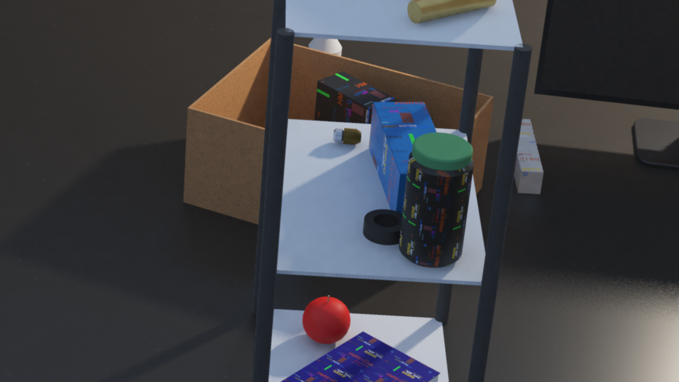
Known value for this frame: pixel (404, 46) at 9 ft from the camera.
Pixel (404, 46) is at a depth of 9 ft.
